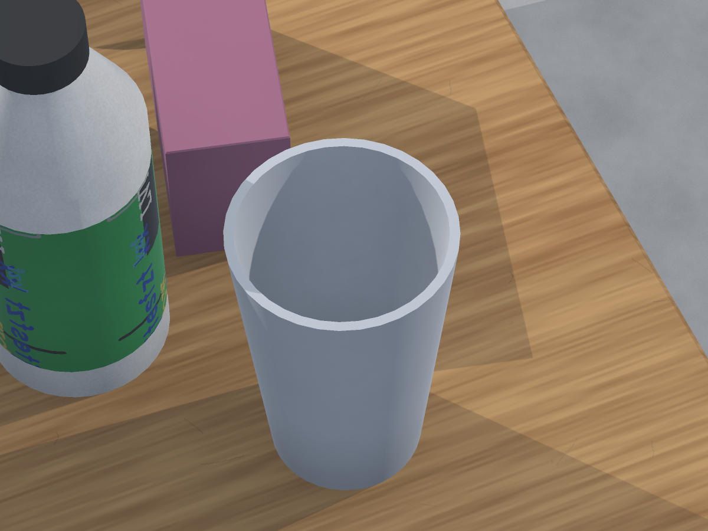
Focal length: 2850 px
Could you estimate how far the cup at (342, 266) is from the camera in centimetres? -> 87.9 cm
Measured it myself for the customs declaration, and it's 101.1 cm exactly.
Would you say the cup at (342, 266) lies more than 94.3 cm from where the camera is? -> Yes
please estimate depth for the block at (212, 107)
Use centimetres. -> 104.5 cm
